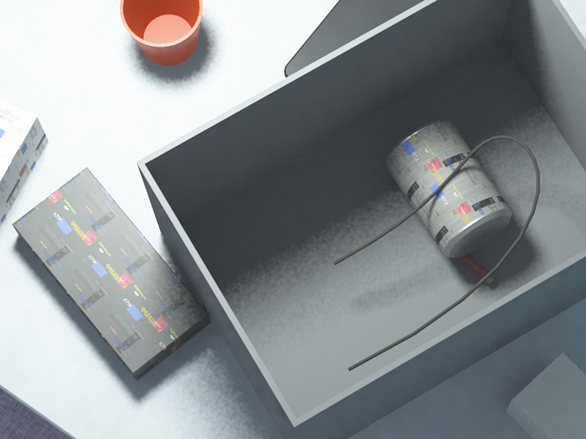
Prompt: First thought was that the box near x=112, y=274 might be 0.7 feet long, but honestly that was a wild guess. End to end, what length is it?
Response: About 0.6 feet

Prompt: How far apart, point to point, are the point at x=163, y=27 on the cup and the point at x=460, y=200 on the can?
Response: About 1.1 feet

